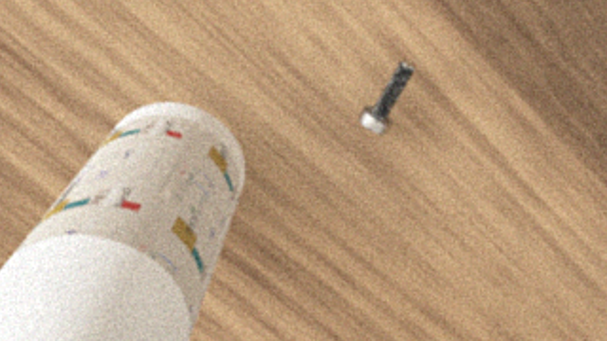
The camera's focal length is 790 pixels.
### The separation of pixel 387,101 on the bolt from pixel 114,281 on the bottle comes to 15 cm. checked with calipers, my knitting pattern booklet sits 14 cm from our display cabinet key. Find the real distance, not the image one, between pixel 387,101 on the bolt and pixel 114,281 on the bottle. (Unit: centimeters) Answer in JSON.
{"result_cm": 15}

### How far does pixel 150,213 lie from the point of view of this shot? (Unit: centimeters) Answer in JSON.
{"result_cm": 27.6}

